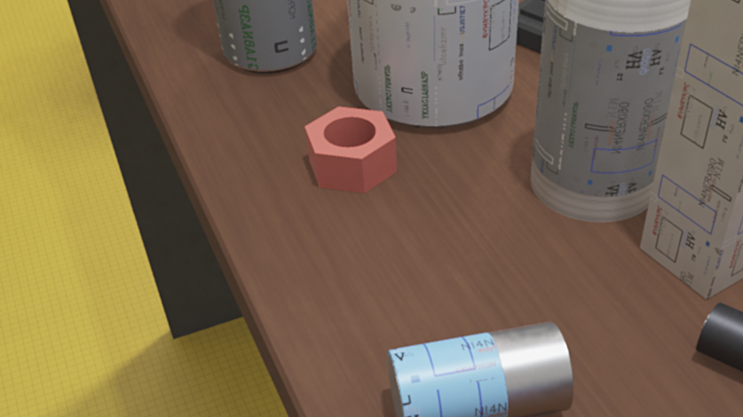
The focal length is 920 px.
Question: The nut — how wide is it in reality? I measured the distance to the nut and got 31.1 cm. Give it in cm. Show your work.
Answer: Depth ~ 31.1 cm (given)
Edge pixels: (308, 151), (395, 147)
Size in the image = sqrt((395 - 308)**2 + (151 - 147)**2) = 87 px
True size = depth * size in the image / focal length = 31.1 * 87 / 920 = 2.9 cm
